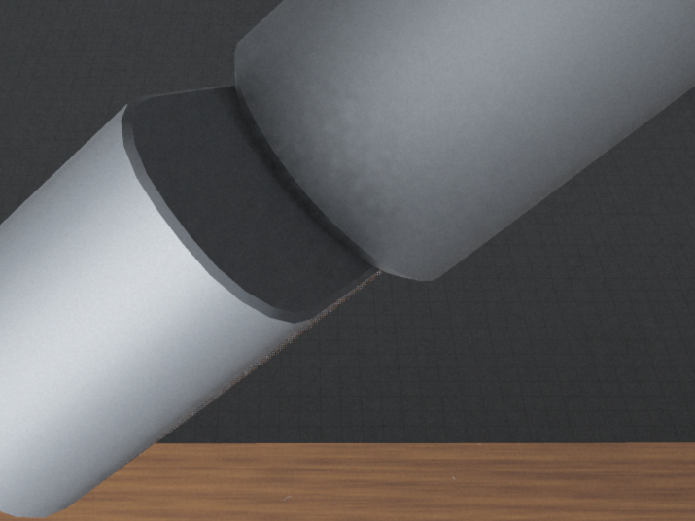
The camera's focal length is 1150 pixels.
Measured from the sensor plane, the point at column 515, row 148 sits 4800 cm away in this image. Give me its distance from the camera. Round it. About 18 cm, going by the photo. Is 4800 cm a typo?
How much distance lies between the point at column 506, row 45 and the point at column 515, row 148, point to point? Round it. 2 cm
